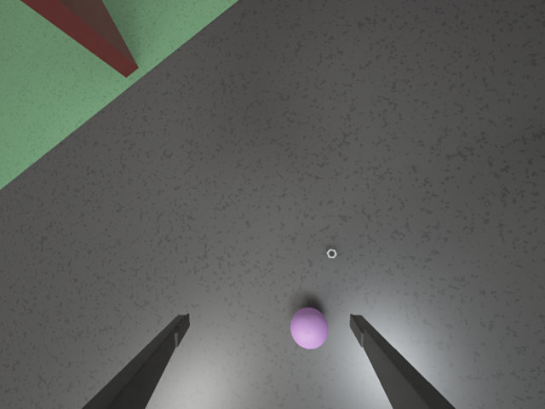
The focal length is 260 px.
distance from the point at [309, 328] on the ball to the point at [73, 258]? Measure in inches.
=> 14
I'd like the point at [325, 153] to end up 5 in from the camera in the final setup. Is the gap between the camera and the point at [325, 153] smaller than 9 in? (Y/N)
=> N
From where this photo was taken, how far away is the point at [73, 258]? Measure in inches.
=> 15
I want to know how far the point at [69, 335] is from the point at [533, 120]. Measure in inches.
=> 25
